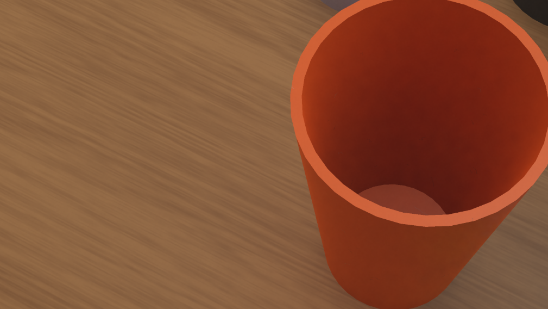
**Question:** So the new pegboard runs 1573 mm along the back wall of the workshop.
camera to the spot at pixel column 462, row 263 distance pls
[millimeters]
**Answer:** 296

